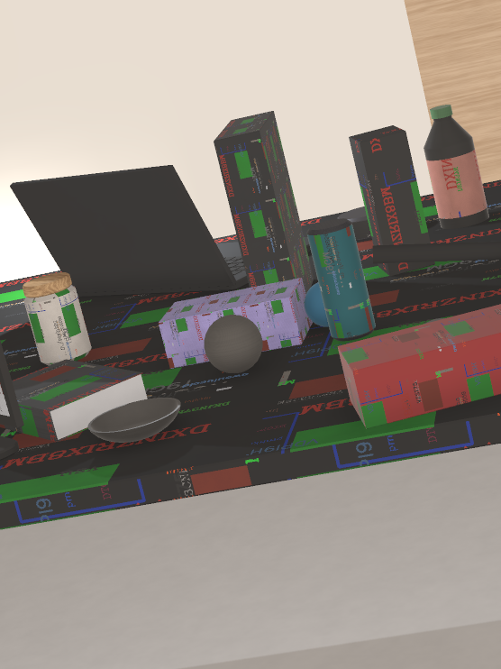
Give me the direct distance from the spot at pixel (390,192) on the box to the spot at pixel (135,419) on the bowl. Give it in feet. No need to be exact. 2 feet
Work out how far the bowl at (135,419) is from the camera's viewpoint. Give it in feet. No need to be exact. 6 feet
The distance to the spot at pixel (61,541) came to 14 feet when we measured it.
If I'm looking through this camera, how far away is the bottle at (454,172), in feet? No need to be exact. 8 feet
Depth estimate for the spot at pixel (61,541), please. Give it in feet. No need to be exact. 14 feet
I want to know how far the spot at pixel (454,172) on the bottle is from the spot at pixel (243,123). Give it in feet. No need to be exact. 1 foot
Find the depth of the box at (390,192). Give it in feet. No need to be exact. 7 feet
